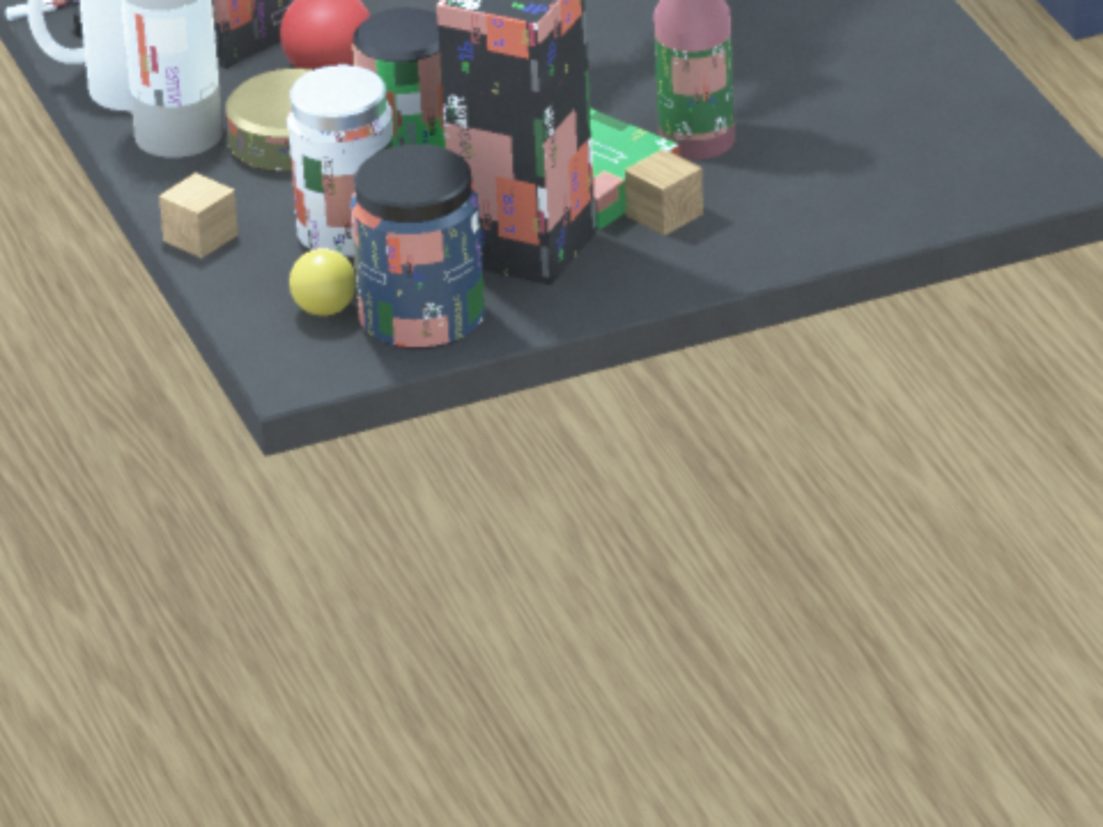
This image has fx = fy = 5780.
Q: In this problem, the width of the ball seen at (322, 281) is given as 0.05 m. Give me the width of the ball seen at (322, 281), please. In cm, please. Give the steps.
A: Real size ≈ 5.0 cm (given)
So the width is 5.0 cm.
